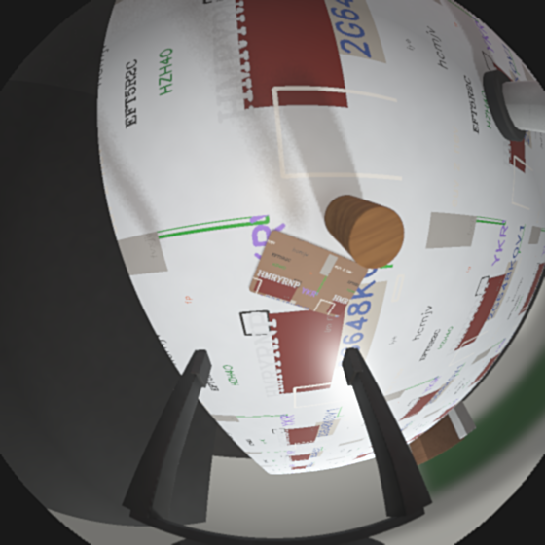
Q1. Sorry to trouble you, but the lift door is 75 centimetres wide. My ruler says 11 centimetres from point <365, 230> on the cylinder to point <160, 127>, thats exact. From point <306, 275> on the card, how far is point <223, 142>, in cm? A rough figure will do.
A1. 8

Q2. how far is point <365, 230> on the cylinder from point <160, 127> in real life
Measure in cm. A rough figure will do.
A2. 11

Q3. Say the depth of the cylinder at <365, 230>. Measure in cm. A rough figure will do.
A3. 7

